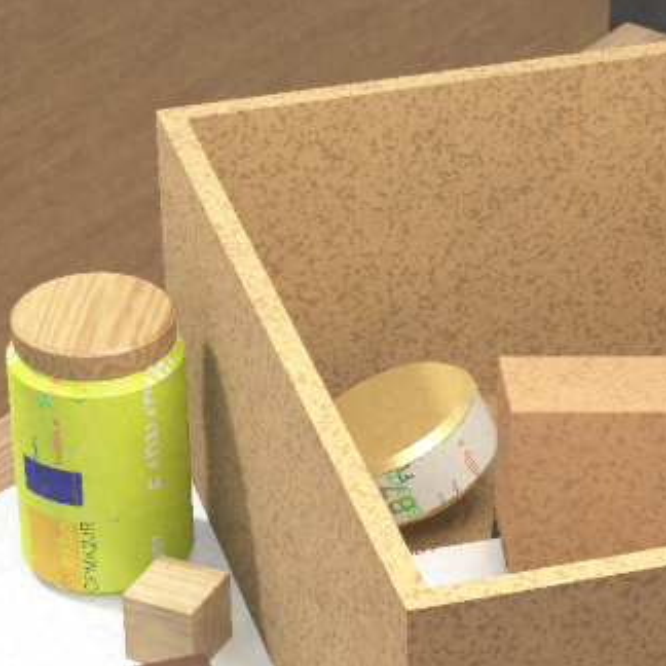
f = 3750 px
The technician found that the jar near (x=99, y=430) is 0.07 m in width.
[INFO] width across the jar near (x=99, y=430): 0.07 m.
